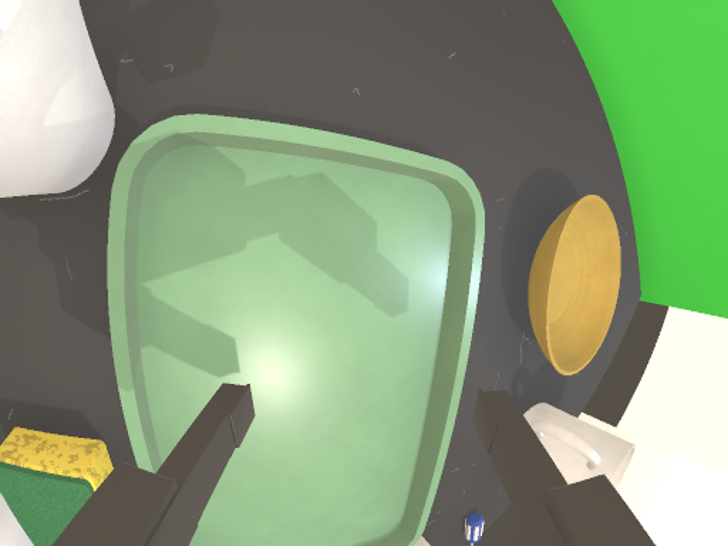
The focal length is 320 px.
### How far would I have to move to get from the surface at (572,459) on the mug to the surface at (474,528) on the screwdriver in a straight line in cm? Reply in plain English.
Roughly 12.7 cm.

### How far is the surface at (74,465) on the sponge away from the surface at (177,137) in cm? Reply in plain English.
They're about 15.3 cm apart.

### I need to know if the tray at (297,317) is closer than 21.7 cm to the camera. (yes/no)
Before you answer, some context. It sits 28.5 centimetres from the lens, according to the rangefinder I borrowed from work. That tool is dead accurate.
No

